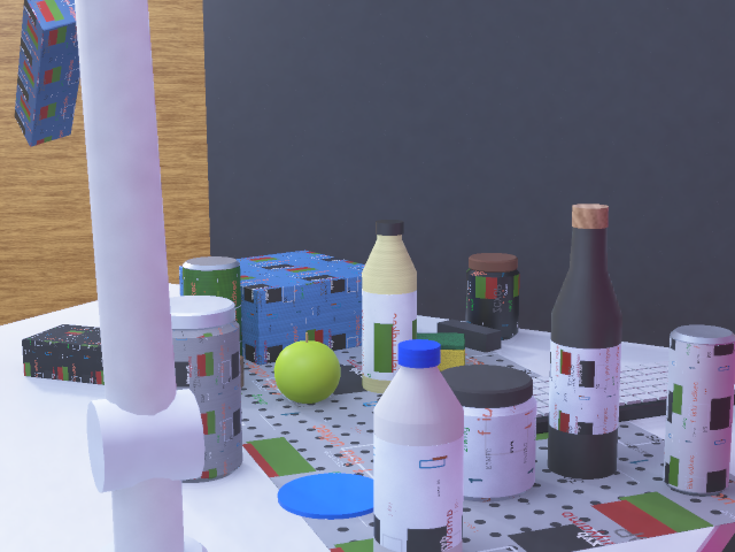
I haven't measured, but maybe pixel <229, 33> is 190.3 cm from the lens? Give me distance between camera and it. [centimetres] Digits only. 184.7
